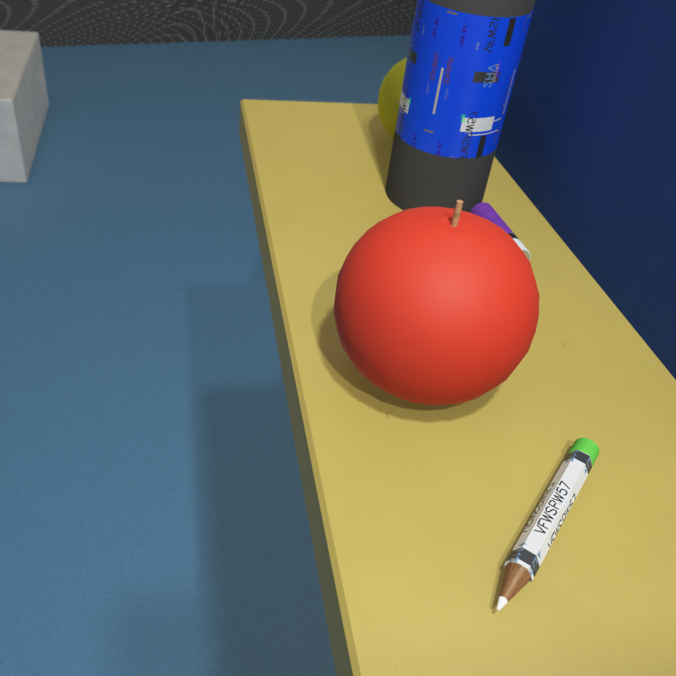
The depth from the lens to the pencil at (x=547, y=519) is 26 centimeters.
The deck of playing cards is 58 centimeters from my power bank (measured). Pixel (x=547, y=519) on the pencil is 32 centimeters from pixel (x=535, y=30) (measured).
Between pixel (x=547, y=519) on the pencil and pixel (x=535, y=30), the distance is 32 centimeters.
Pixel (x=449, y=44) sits 37 centimeters from the camera.
